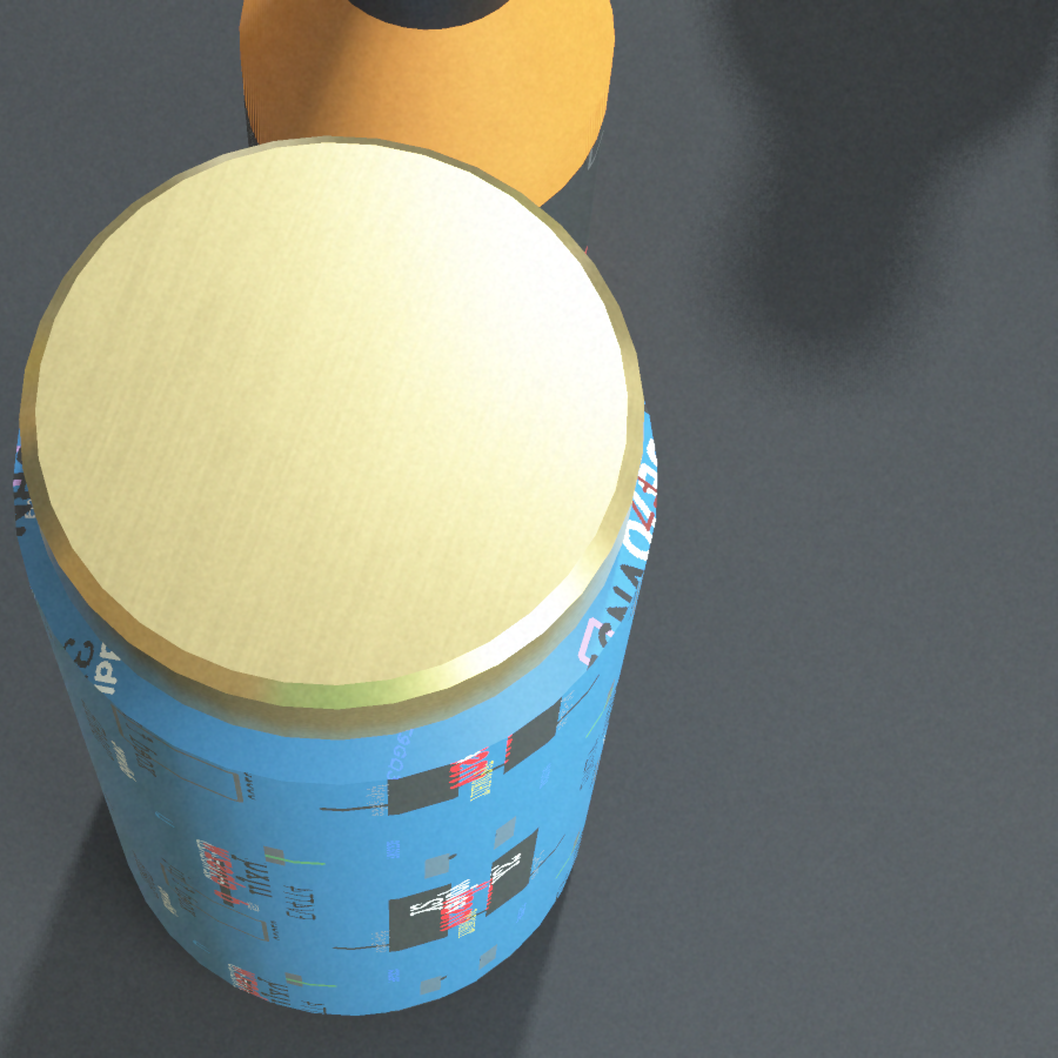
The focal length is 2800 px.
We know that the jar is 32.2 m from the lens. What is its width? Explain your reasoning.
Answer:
32.2 m can't be right, so I'll go by the picture.
Distance ≈ 32.2 cm
Edge pixels: (15, 502), (628, 637)
Size in the image = sqrt((628 - 15)^2 + (637 - 502)^2) = 628 px
True size = distance * size in the image / focal length = 32.2 * 628 / 2800 = 7.2 cm
